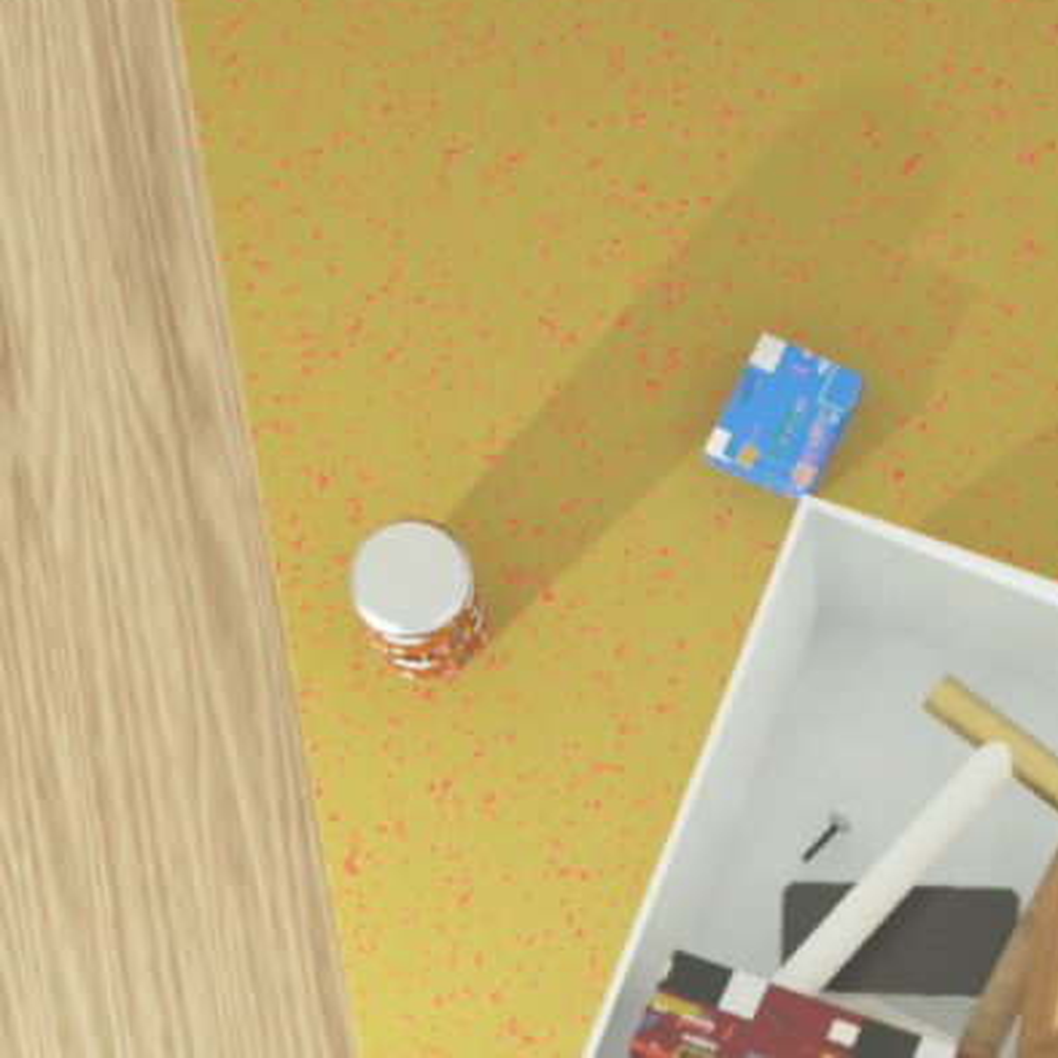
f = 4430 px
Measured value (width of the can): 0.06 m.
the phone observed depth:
2.28 m
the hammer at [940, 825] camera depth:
2.22 m
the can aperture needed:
0.06 m
